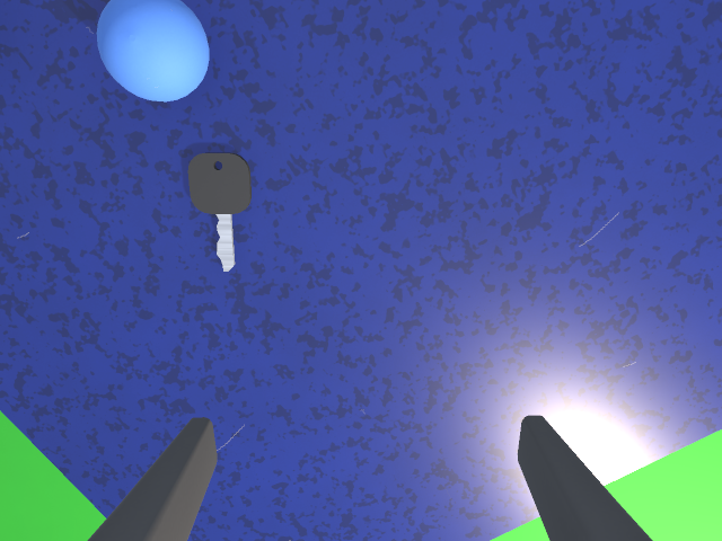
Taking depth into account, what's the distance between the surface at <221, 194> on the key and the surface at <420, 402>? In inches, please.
5.8 inches
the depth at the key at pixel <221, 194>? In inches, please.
8.5 inches
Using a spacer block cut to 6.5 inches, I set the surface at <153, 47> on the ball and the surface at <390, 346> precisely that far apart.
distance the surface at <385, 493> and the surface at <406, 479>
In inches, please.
0.6 inches
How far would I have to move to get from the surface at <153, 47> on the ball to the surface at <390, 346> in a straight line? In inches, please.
6.5 inches
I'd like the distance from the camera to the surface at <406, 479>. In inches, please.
10.5 inches
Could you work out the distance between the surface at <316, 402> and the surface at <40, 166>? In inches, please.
6.8 inches
